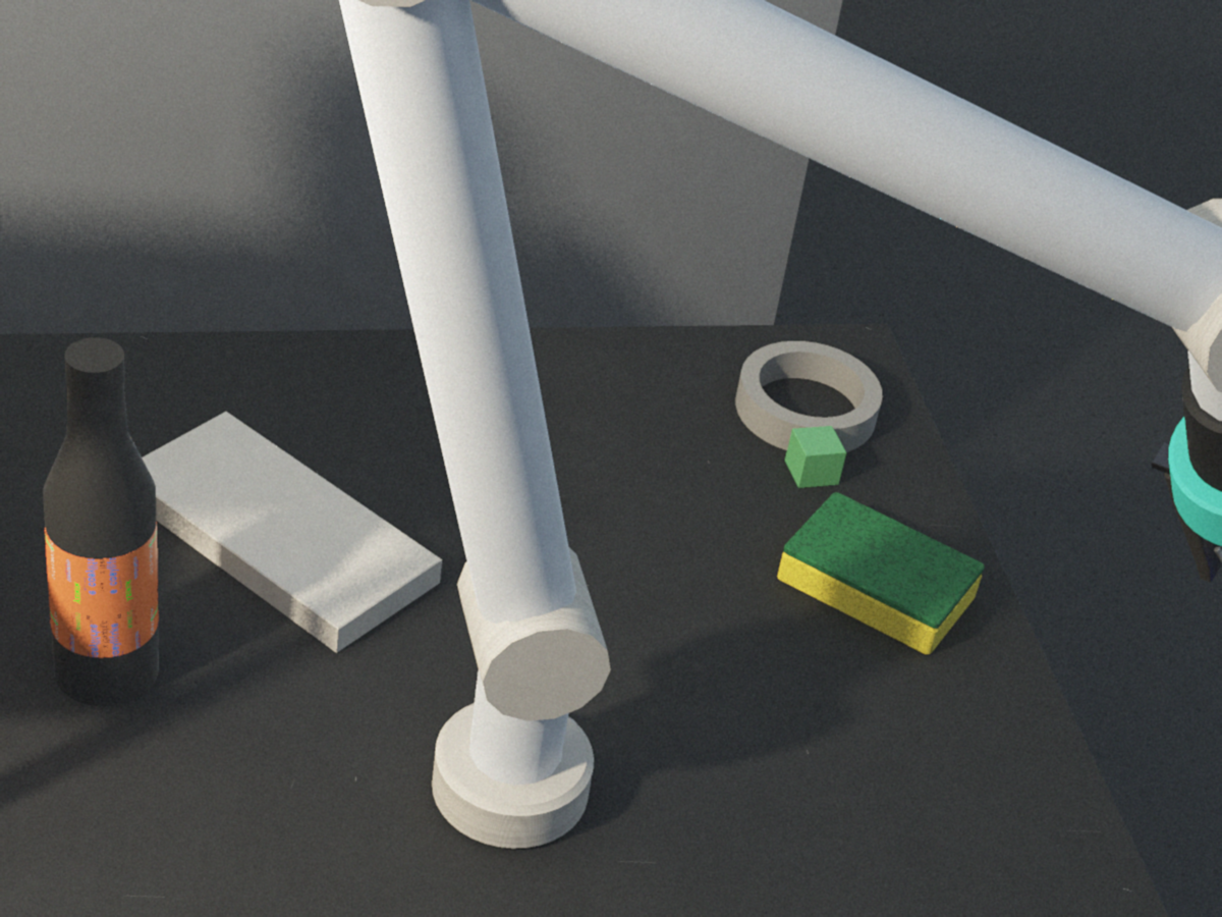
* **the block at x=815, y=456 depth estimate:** 56.5 in.
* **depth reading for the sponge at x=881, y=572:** 53.1 in.
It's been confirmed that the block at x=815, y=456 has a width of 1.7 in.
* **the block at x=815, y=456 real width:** 1.7 in.
